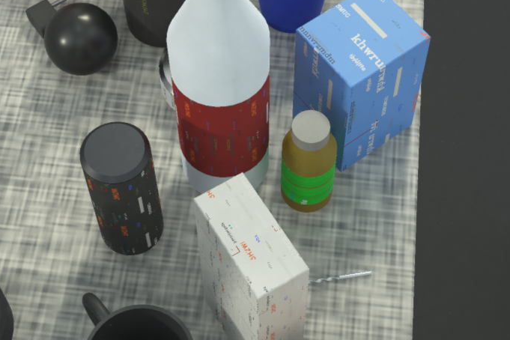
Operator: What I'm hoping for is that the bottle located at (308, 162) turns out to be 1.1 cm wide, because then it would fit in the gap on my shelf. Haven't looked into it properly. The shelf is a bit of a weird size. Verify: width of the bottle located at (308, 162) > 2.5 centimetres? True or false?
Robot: True.
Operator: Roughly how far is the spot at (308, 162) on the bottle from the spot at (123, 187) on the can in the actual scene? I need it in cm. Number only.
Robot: 15.2
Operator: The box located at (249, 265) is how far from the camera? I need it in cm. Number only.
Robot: 69.9
